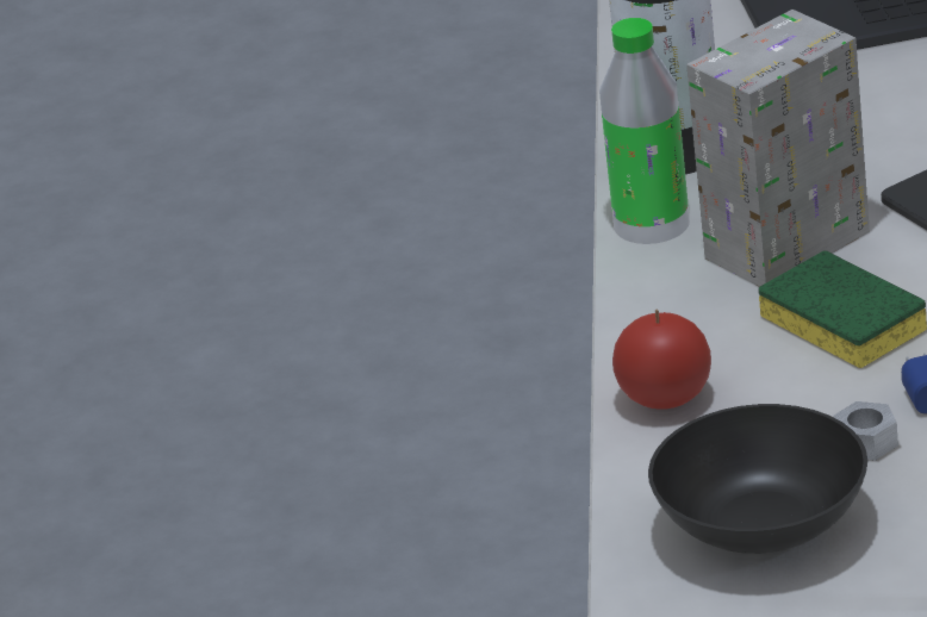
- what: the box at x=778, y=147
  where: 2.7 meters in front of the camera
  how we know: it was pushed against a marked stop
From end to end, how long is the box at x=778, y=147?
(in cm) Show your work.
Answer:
Distance from the camera ≈ 270.0 cm (from the question)
Edge pixels: (768, 21), (791, 267)
Apparent size = sqrt((791 - 768)^2 + (267 - 21)^2) = 247 px
Focal length ≈ 4270 px
True size = distance from the camera * apparent size / focal length = 270.0 * 247 / 4270 = 15.6 cm
